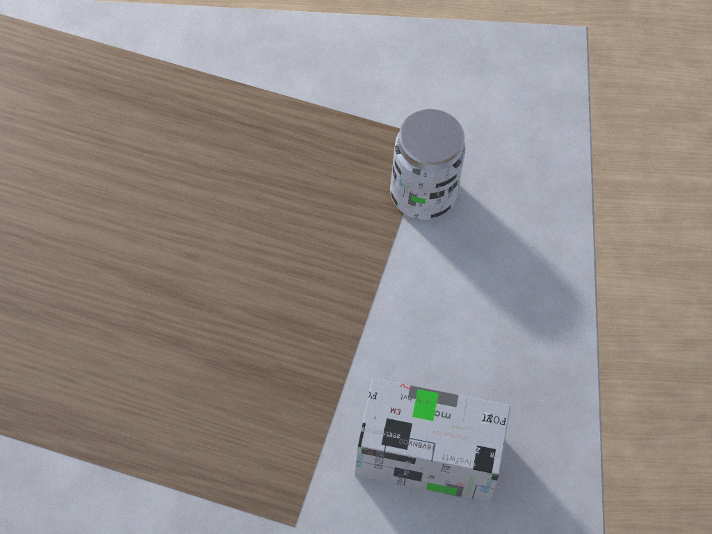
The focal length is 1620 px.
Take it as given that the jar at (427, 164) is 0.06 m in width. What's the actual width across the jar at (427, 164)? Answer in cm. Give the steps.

Actual size = 6.0 cm (from the question)
No estimate is needed, so the answer is 6.0 cm.
